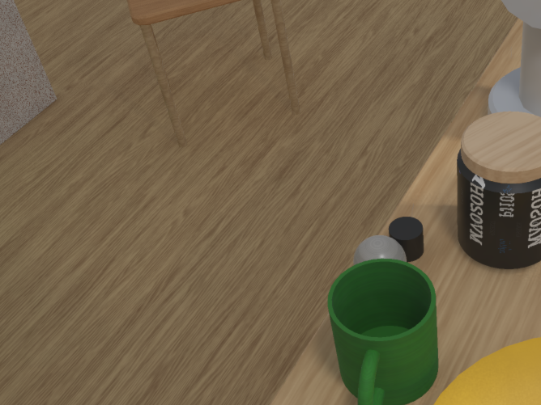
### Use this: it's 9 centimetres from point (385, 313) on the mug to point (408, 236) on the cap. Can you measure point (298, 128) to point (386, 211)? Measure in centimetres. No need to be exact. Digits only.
58

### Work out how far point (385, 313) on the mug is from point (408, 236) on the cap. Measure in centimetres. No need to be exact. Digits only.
9

